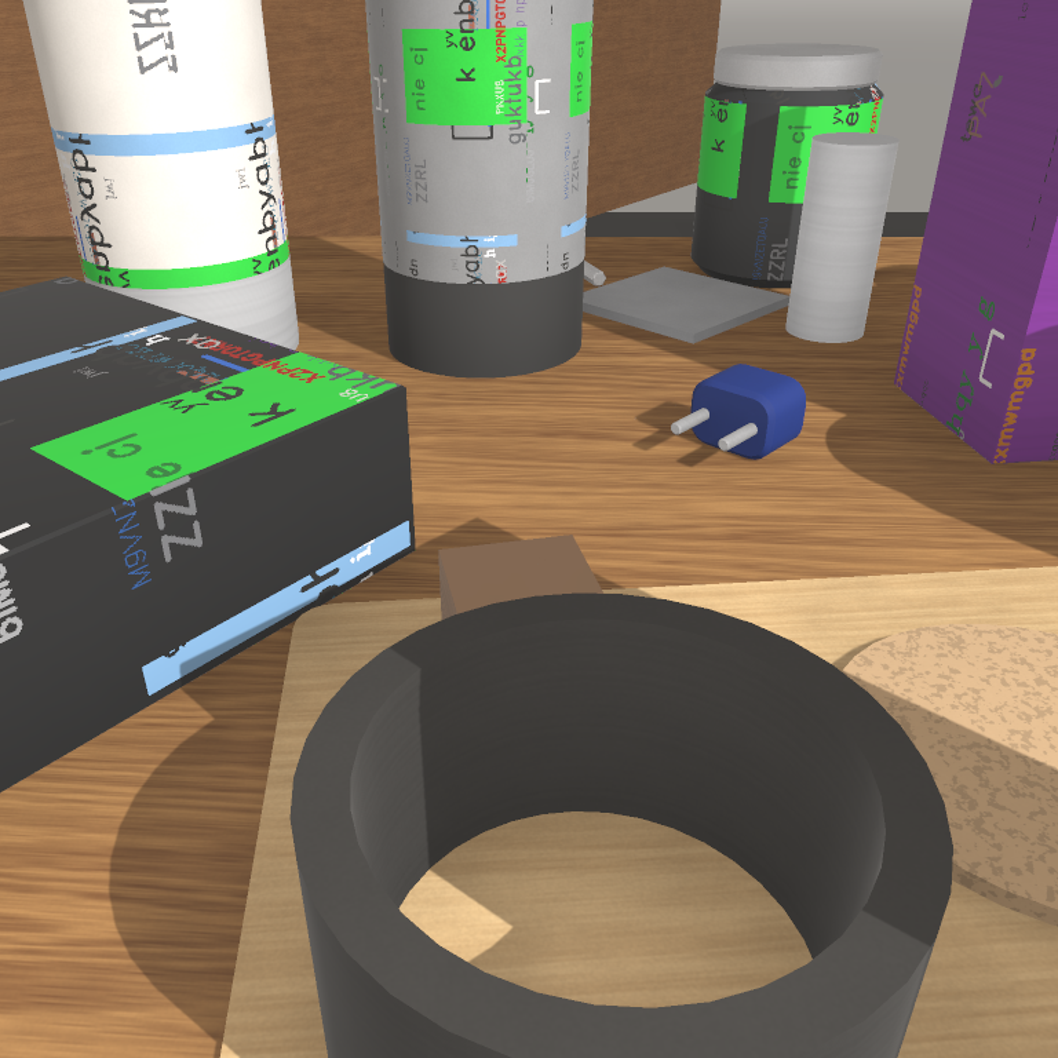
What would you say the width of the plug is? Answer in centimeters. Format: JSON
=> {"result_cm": 3.9}
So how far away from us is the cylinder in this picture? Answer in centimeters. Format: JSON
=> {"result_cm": 42.1}
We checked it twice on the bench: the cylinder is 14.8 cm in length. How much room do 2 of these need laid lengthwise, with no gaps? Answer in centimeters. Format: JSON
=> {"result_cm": 29.6}
